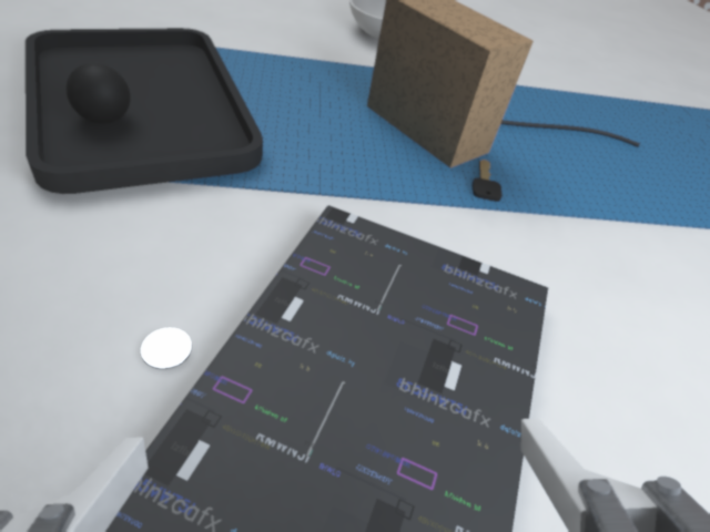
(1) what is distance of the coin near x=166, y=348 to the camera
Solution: 9.5 in.
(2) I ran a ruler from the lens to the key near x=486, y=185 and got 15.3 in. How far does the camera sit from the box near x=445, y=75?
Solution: 14.7 in.
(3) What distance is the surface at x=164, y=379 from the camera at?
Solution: 9.5 in.
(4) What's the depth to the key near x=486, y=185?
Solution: 15.3 in.
